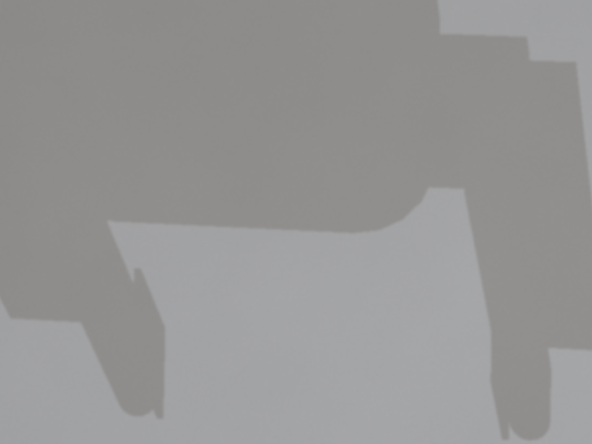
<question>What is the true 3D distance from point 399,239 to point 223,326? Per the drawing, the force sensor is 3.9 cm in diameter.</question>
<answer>4.3 cm</answer>
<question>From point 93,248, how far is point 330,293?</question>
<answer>5.4 cm</answer>
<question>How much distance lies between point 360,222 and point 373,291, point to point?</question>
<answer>1.6 cm</answer>
